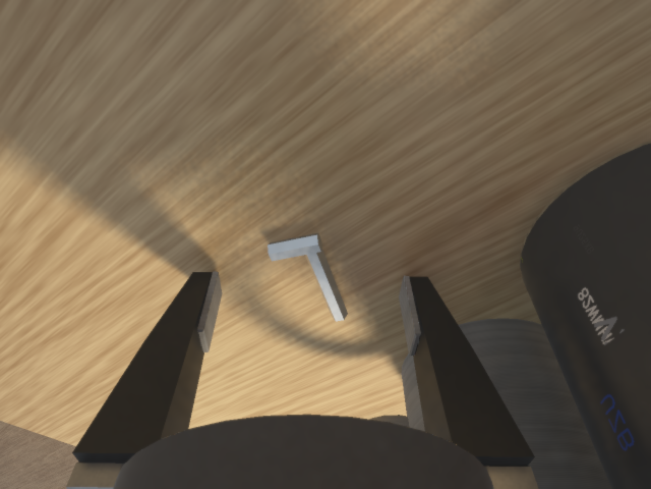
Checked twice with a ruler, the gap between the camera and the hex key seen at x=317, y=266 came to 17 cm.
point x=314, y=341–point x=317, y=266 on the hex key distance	6 cm
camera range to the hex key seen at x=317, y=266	17 cm
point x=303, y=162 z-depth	15 cm
